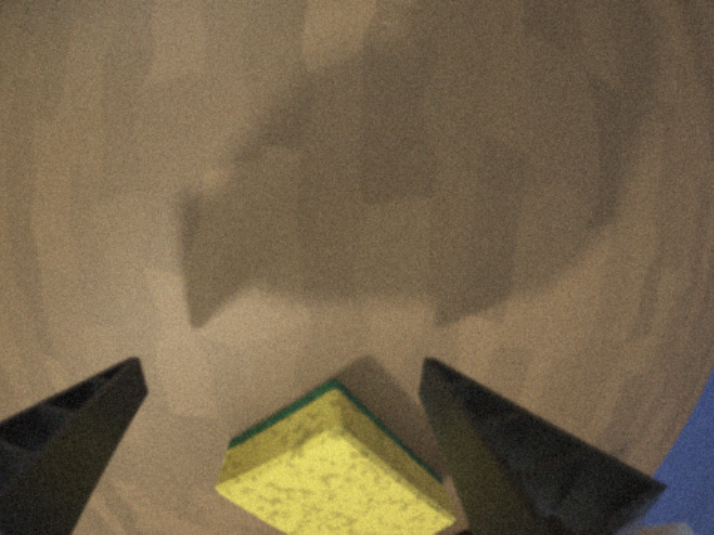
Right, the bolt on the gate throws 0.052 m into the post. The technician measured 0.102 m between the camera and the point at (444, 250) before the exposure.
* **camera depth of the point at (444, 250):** 0.102 m.
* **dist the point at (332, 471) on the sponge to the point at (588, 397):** 0.134 m.
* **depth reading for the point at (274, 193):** 0.091 m.
